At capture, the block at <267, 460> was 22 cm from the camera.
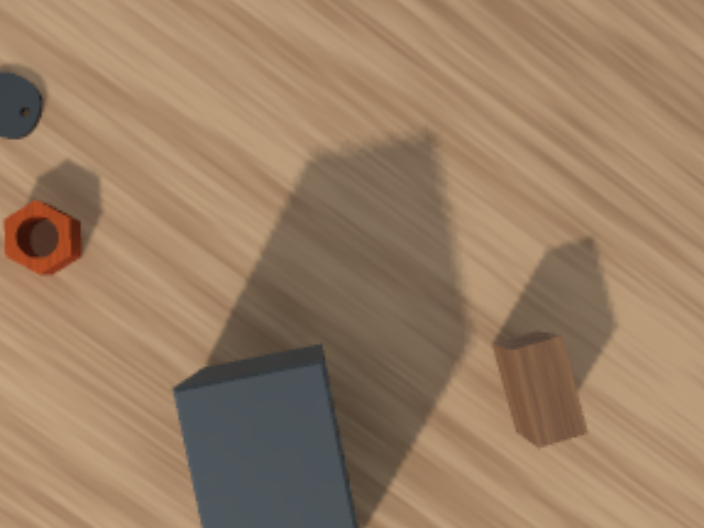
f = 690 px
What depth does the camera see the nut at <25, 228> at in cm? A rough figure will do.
28 cm
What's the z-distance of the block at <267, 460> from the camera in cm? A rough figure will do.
22 cm
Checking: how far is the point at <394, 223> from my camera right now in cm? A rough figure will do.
29 cm
